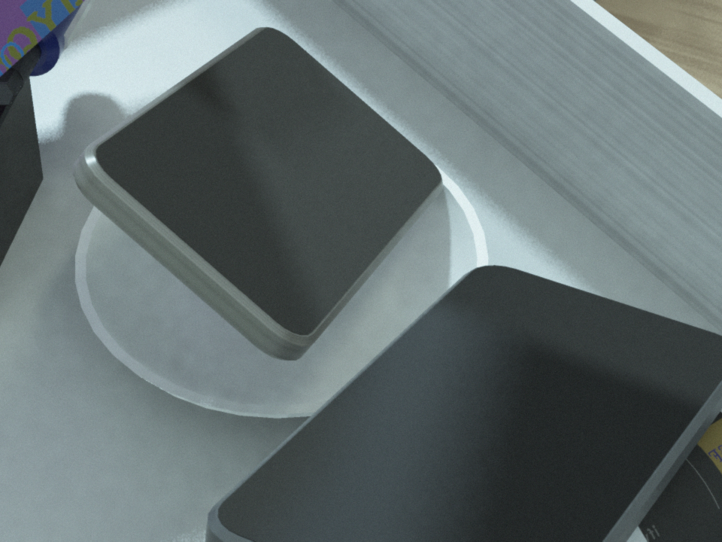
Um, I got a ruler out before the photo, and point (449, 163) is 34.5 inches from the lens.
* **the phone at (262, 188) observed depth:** 28.3 inches
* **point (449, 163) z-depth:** 34.5 inches
